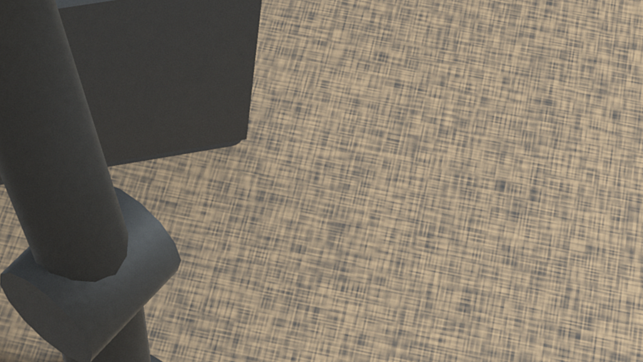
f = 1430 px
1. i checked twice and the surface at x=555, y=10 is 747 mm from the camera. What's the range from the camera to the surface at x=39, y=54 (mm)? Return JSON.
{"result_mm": 393}
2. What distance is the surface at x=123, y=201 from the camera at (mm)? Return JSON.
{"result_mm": 486}
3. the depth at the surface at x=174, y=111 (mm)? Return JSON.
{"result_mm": 637}
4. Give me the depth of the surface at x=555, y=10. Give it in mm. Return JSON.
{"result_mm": 747}
